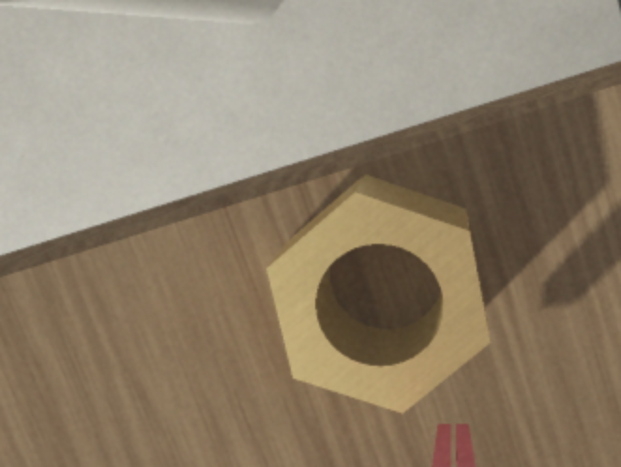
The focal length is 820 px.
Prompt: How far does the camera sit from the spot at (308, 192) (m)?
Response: 0.172

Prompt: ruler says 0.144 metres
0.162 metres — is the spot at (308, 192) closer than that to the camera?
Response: yes

